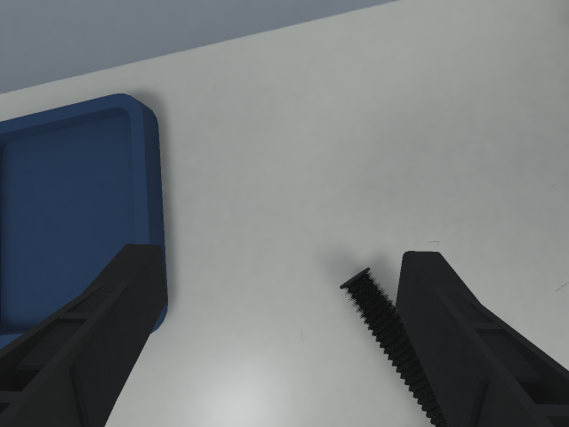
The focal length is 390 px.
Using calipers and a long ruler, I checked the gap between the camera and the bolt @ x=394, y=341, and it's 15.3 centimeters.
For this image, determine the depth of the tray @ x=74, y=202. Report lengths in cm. 22 centimeters
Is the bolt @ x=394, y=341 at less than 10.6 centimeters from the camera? nope
